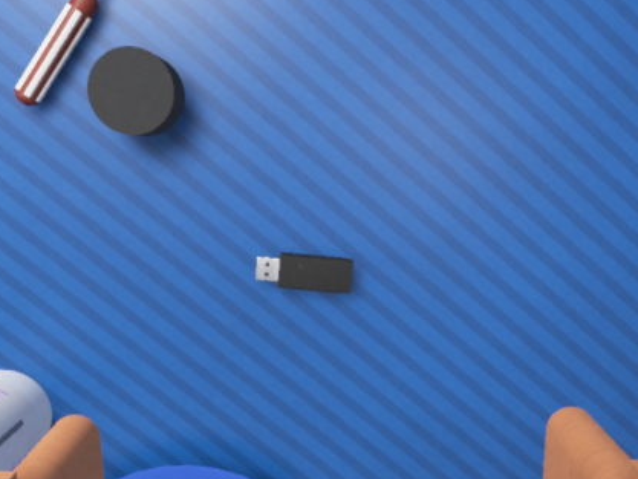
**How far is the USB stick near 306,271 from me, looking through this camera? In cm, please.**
32.3

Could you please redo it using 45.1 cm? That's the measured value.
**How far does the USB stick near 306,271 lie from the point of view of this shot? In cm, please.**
45.1

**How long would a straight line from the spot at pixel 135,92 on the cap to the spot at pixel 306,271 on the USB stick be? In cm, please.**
16.7

